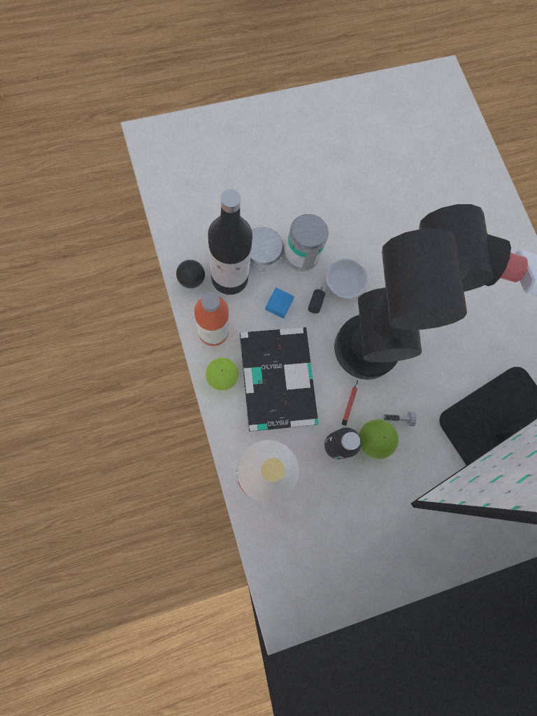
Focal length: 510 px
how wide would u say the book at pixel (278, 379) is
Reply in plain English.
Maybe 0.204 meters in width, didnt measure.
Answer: 0.133 meters wide.
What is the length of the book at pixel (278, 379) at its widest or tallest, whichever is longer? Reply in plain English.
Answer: It's about 0.192 meters long.
